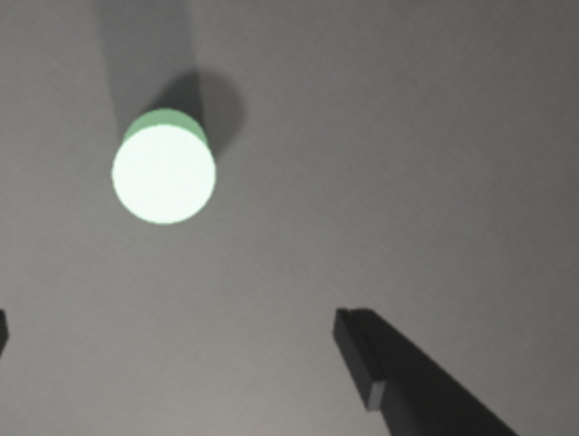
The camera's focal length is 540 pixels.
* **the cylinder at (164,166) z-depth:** 21 cm
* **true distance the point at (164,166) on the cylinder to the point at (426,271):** 17 cm
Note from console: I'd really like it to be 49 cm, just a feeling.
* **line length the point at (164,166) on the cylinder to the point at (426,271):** 17 cm
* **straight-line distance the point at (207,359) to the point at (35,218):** 12 cm
